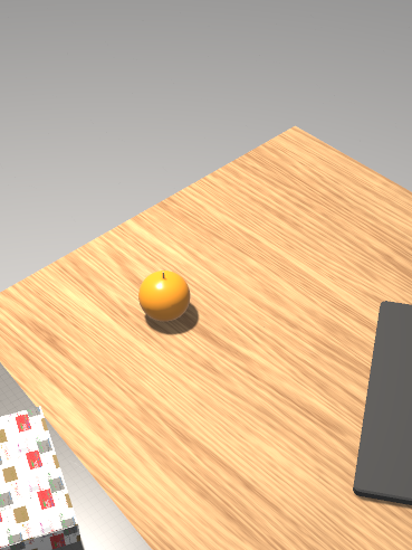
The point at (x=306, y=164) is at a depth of 57 inches.
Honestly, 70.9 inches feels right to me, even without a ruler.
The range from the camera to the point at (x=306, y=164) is 57 inches.
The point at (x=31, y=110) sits 124.9 inches from the camera.
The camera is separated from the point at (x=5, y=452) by 39.6 inches.
